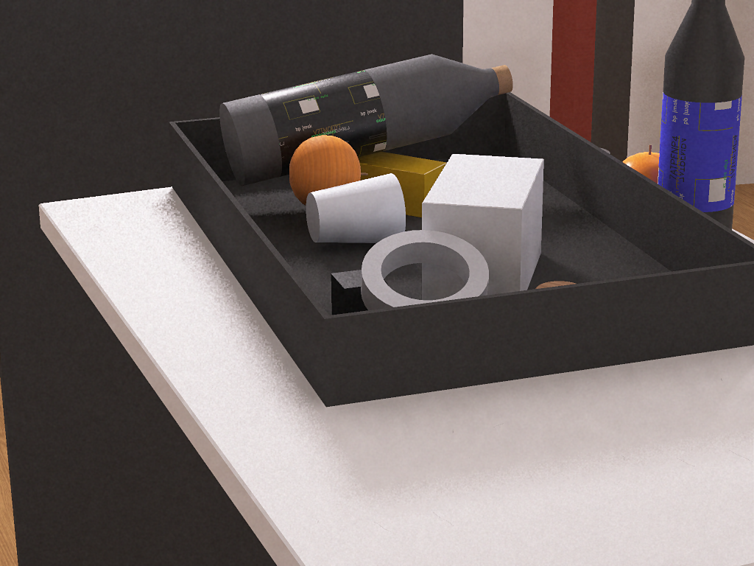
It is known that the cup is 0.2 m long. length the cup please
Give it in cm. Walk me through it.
Physical size = 20.0 cm (given)
So the length is 20.0 cm.
